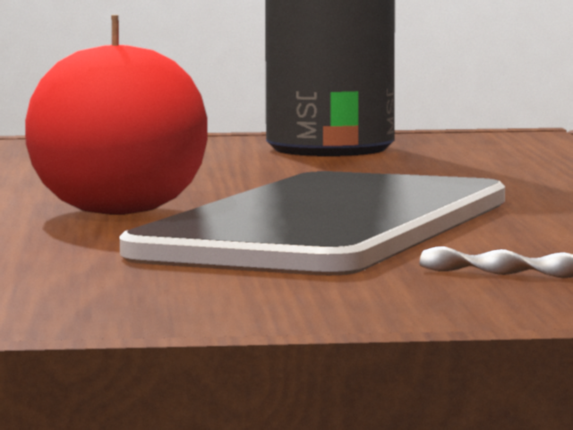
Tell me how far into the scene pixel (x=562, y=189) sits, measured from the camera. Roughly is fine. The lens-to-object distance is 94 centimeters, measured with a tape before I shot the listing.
94 centimeters
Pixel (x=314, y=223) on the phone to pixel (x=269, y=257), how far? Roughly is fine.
5 centimeters
